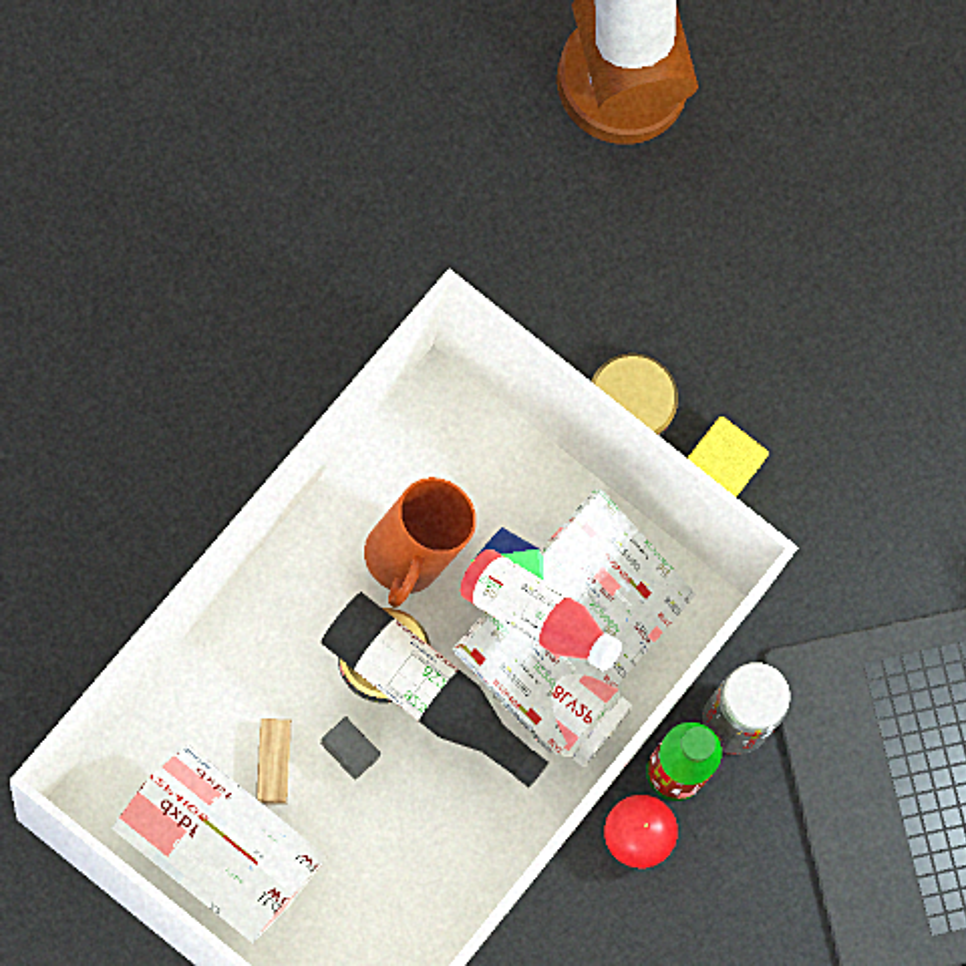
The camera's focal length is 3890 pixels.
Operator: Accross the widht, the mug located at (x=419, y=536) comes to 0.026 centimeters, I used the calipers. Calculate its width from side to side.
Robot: Roughly 7 centimeters. The 0.026 centimeters figure must have the wrong number or unit.
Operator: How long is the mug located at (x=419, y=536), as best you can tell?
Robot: 12 centimeters
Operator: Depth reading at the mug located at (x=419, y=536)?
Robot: 364 centimeters
